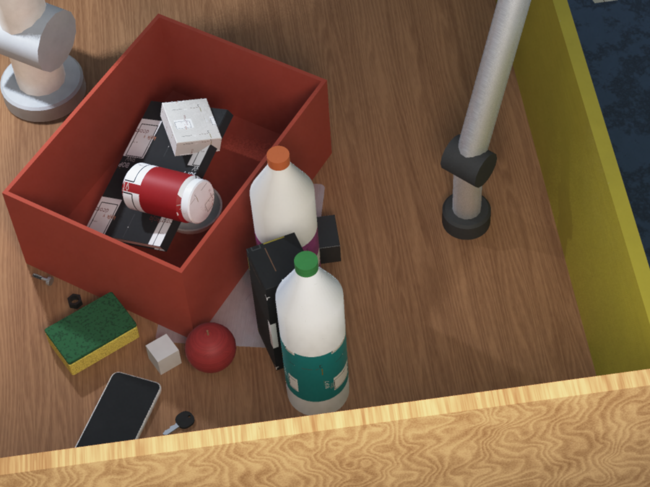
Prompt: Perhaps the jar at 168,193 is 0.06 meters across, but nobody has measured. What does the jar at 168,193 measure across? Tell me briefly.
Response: The width of the jar at 168,193 is 0.07 meters.

